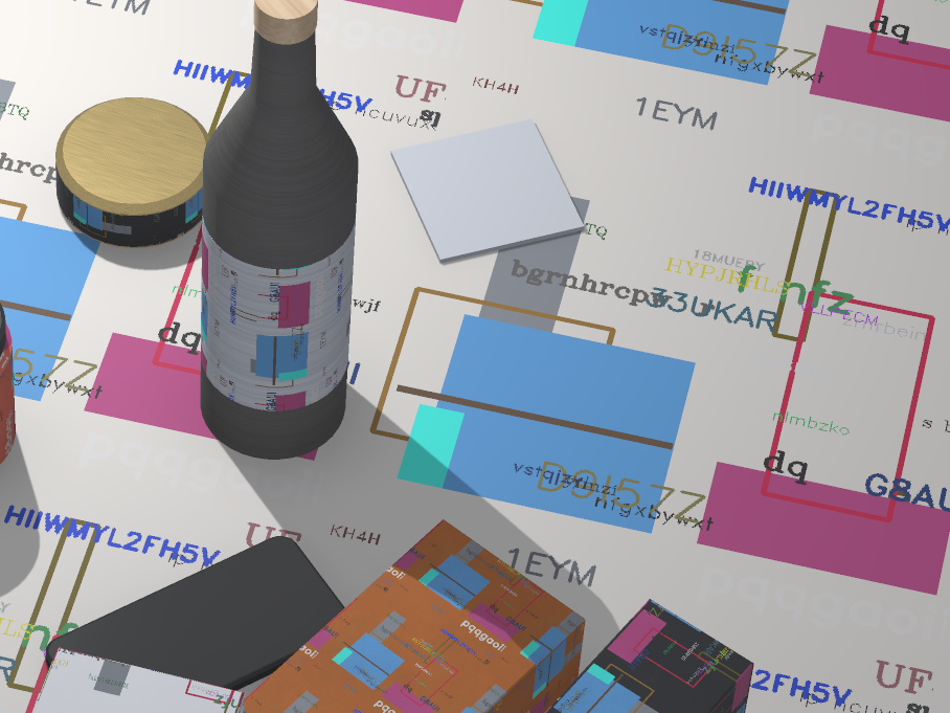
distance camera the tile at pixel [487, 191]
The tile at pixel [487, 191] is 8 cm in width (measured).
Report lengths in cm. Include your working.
Physical size = 8.0 cm (from the question)
Edges: (414, 207), (558, 173)
Size in pixels = √((558 − 414)² + (207 − 173)²) = 148 px
Focal length ≈ 4340 px
Distance from the camera = focal length × physical size / size in pixels = 4340 × 8.0 / 148 = 234.6 cm
